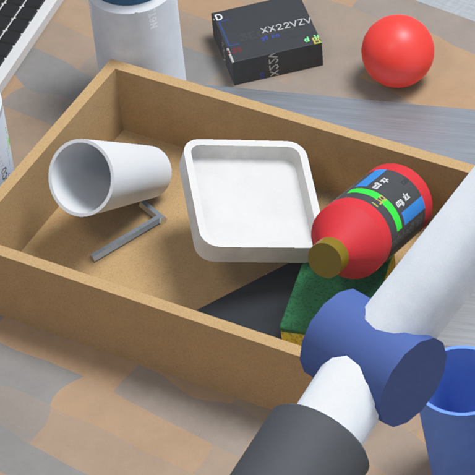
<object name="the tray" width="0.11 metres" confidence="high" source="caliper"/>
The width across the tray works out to 0.11 metres.
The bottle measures 0.06 metres across.
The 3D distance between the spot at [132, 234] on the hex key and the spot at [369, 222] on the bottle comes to 0.25 metres.
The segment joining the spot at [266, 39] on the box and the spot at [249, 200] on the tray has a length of 0.25 metres.
